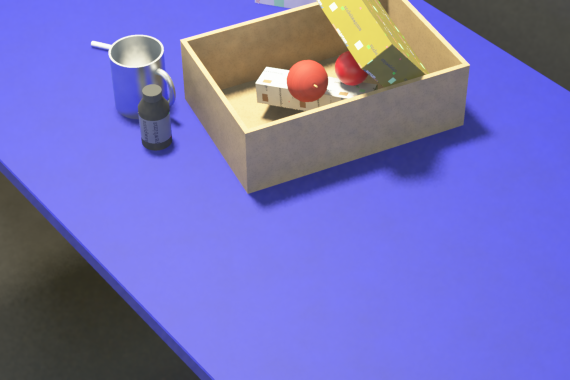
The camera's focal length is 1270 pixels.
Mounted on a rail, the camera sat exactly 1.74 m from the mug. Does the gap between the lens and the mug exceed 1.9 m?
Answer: No.
